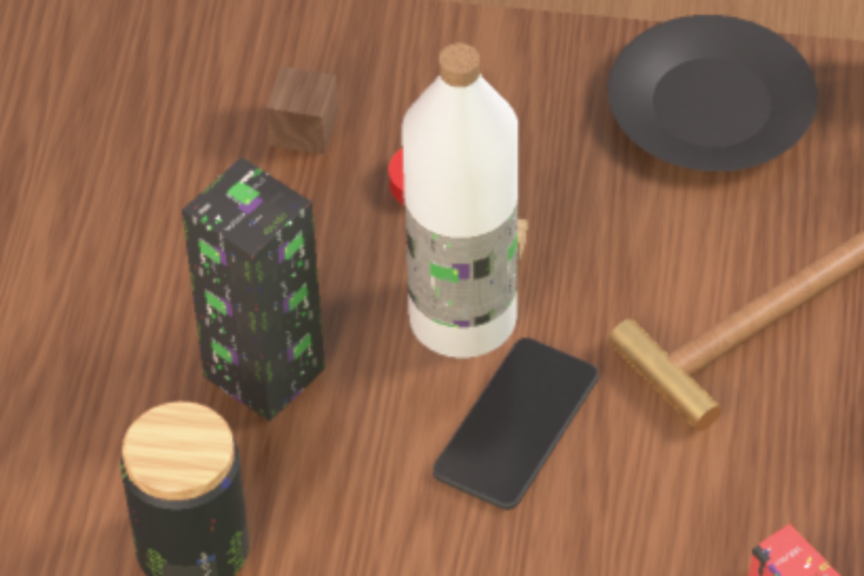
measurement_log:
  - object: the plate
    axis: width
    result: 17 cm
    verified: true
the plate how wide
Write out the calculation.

Actual size ≈ 17.0 cm (your figure)
No estimate is needed, so the answer is 17.0 cm.
